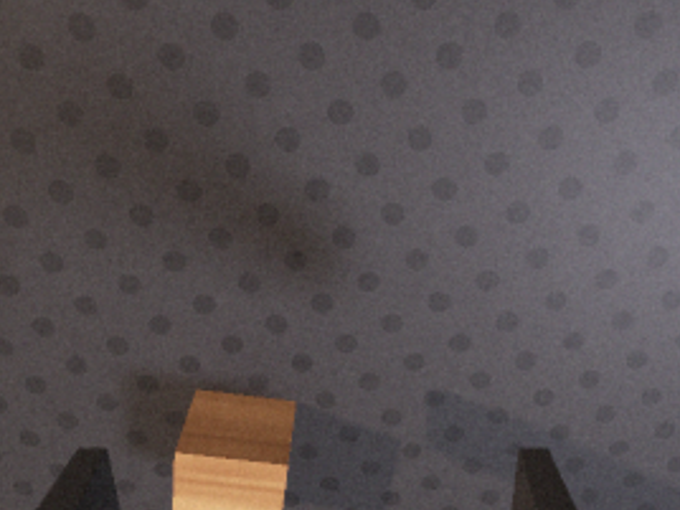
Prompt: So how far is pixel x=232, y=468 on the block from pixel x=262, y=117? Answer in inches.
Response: 3.1 inches

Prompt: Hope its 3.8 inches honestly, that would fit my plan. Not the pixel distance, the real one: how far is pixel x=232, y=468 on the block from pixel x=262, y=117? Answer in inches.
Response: 3.1 inches

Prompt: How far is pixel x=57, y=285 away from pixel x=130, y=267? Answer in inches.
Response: 0.7 inches

